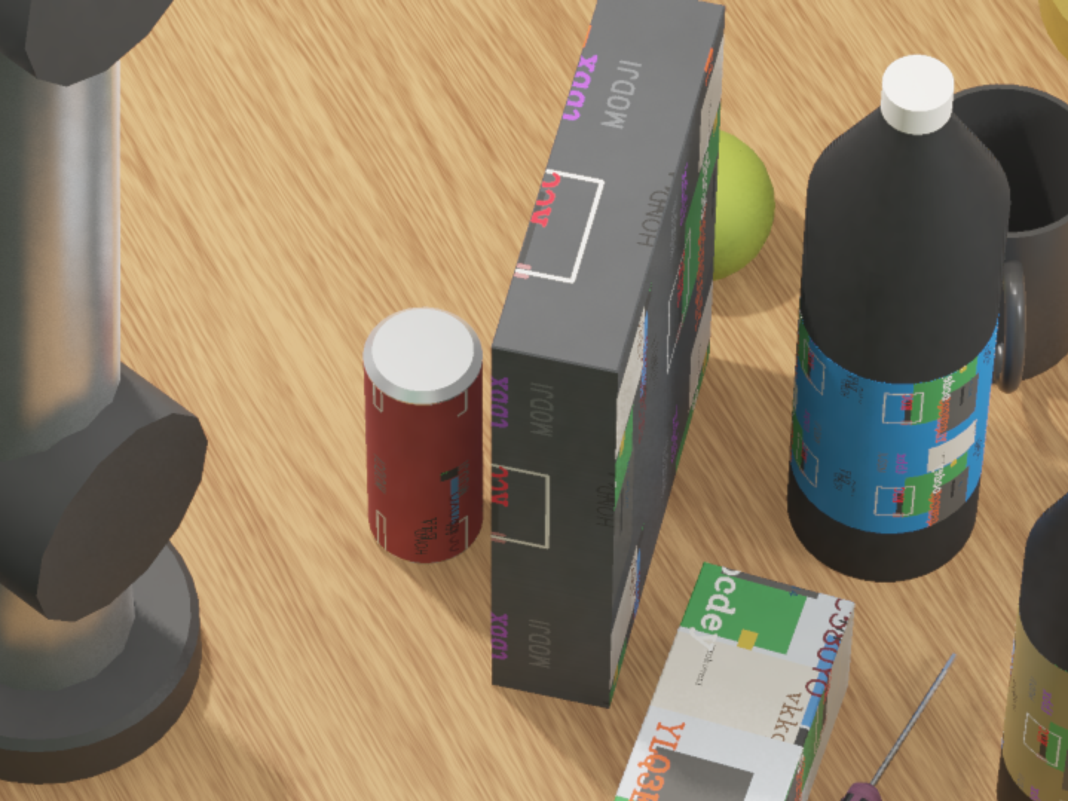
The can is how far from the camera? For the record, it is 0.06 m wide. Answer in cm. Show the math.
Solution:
Actual size = 6.0 cm (given)
Edges: (366, 436), (482, 436)
Apparent size = 482 - 366 = 116 px
Focal length ≈ 6430 px
Distance = focal length * actual size / apparent size = 6430 * 6.0 / 116 = 332.6 cm
